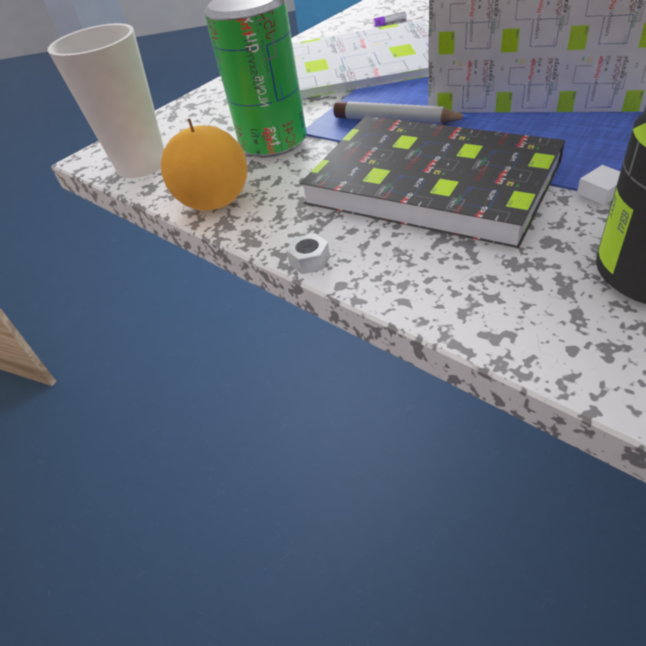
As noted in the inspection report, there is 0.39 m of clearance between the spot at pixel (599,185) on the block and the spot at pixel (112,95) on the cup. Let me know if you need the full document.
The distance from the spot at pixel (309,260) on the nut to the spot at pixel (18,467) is 1.02 m.
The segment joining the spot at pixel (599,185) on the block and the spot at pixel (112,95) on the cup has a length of 0.39 m.
